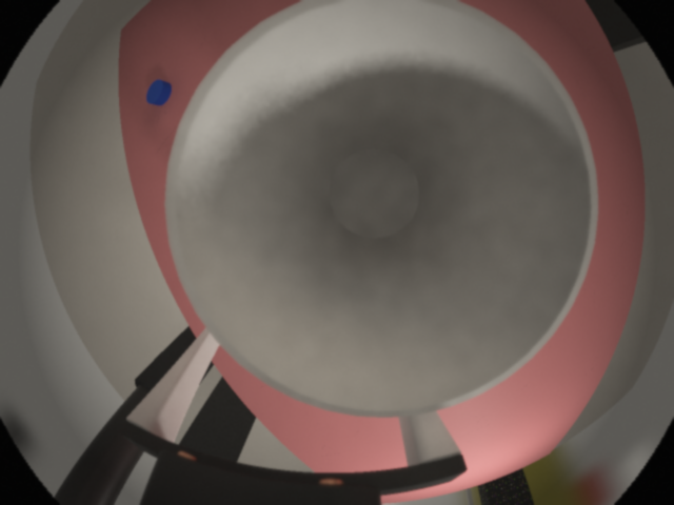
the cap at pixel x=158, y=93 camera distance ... 11 cm
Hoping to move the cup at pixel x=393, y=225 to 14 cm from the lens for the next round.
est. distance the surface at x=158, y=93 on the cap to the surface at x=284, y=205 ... 16 cm
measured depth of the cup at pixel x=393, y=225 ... 13 cm
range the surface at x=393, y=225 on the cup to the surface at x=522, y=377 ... 22 cm
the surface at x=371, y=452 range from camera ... 23 cm
